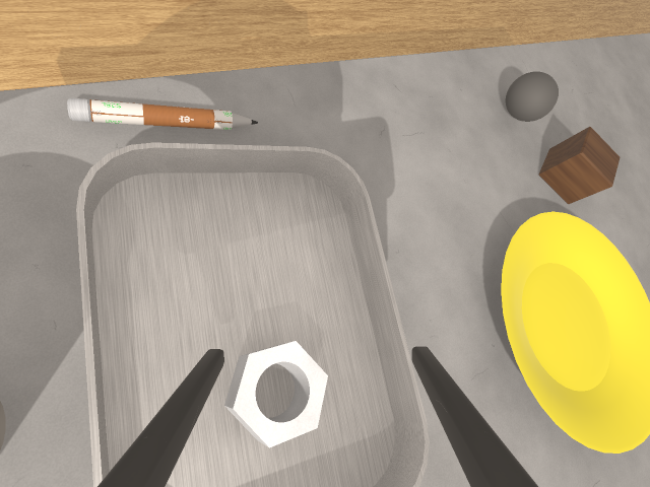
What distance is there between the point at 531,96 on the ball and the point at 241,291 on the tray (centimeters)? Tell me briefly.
About 27.9 cm, straight-line.
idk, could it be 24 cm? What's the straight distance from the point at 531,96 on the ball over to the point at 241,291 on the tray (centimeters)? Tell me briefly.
~27.9 cm
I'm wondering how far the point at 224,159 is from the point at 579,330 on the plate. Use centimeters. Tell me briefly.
About 27.9 cm apart.
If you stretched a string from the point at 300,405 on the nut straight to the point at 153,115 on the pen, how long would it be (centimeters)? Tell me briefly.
roughly 16 cm
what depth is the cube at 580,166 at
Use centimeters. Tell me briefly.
Looks like 30.4 cm.
